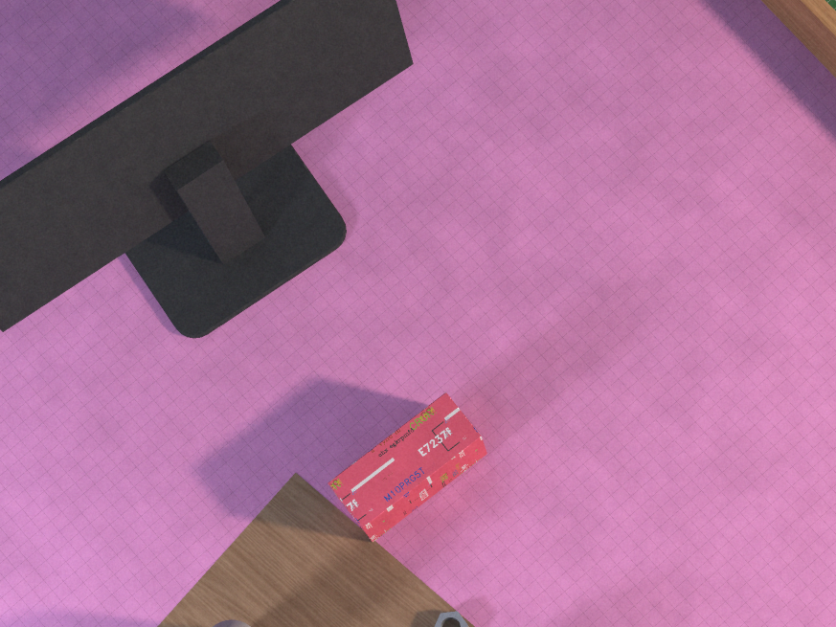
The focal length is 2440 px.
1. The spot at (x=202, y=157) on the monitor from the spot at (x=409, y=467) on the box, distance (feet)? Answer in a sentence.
The Euclidean distance from the spot at (x=202, y=157) on the monitor to the spot at (x=409, y=467) on the box measures 1.3ft.
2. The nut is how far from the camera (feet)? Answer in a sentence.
In camera coordinates, the nut has a depth of 8.5ft.
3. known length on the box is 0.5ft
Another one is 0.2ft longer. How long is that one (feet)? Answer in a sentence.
Going by the figure you gave, it's 0.7ft.
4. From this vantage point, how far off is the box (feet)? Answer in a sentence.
Relative to the camera, the box sits at a depth of 8.2ft.
